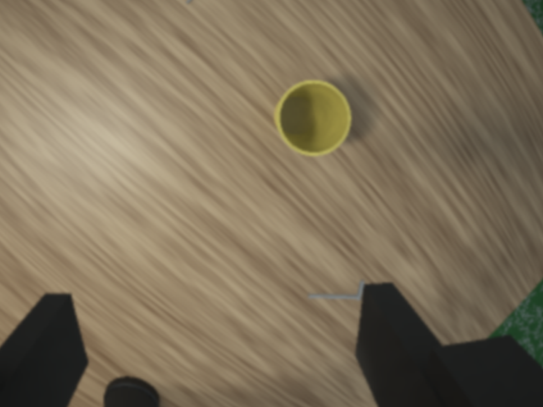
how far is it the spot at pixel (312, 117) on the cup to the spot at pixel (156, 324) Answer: 13.5 in
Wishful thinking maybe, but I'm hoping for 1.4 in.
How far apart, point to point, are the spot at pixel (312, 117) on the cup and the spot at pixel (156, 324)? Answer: 13.5 in
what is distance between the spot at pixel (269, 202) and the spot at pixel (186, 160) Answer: 4.5 in
